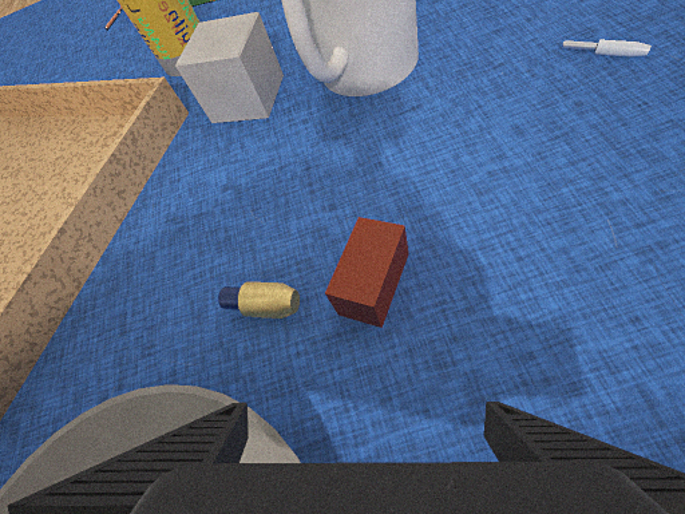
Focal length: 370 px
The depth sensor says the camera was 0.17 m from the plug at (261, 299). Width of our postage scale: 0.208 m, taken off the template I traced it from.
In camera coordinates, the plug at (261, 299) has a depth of 0.17 m.
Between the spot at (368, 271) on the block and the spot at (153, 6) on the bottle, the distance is 0.27 m.
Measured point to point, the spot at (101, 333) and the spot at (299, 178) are 0.142 m apart.
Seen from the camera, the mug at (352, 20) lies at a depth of 0.216 m.
